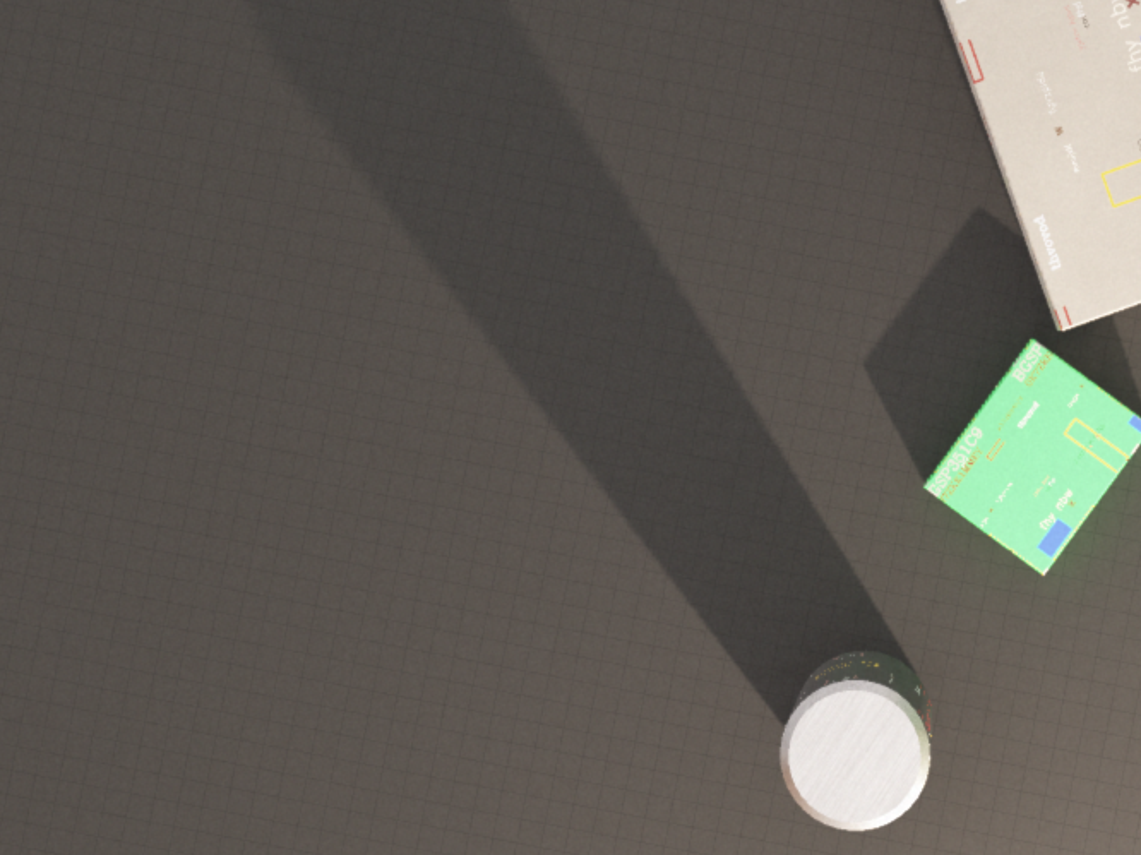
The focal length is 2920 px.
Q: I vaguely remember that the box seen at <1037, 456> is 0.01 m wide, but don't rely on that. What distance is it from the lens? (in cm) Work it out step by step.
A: Actual size ≈ 7.0 cm
Opposite edges: (978, 413), (1097, 500)
Apparent size = sqrt((1097 - 978)^2 + (500 - 413)^2) = 147 px
Distance = focal length * actual size / apparent size = 2920 * 7.0 / 147 = 139.0 cm
